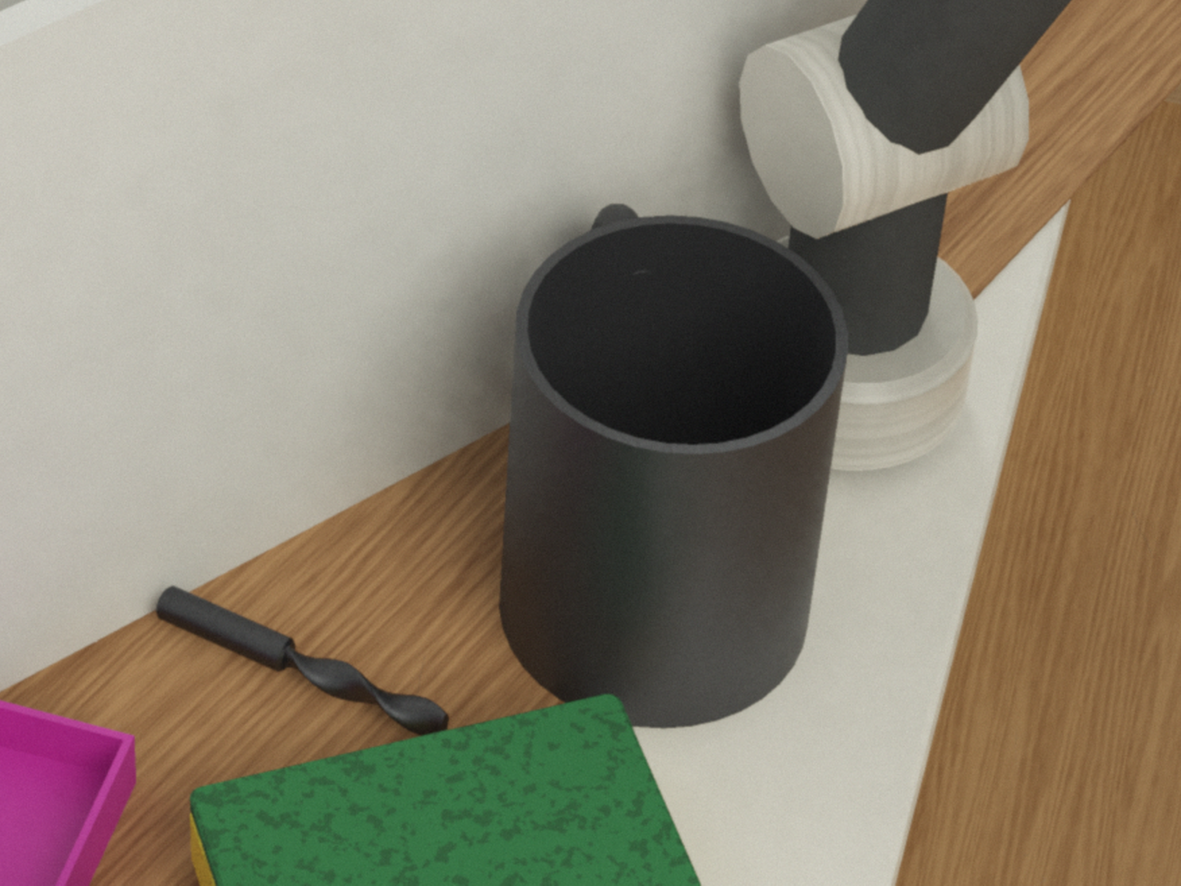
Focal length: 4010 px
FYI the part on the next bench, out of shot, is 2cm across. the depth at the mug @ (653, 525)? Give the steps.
Actual size ~ 8.2 cm
Edges: (509, 447), (826, 494)
Size in pixels = sqrt((826 - 509)**2 + (494 - 447)**2) = 320 px
Distance = focal length * actual size / size in pixels = 4010 * 8.2 / 320 = 102.8 cm
